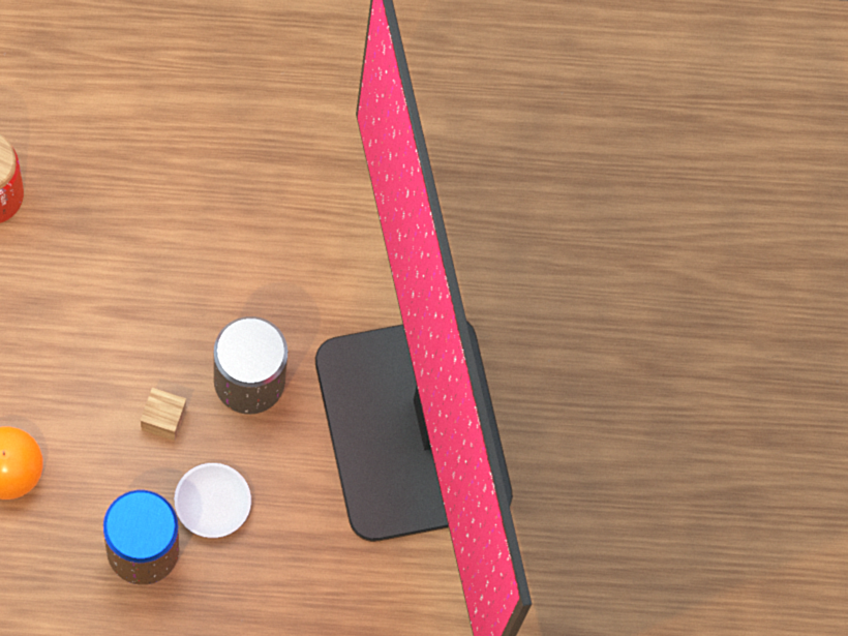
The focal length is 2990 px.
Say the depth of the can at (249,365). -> 2.99 meters.
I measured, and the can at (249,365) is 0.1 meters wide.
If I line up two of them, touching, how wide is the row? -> 0.2 meters.
